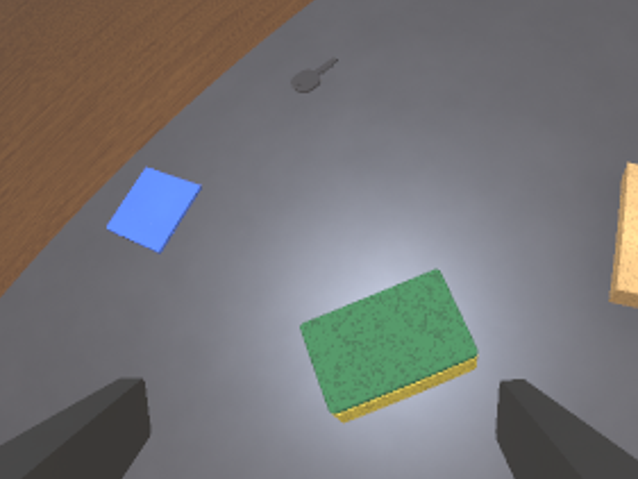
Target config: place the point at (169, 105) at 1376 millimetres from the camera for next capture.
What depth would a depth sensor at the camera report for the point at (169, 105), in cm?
approximately 147.2 cm
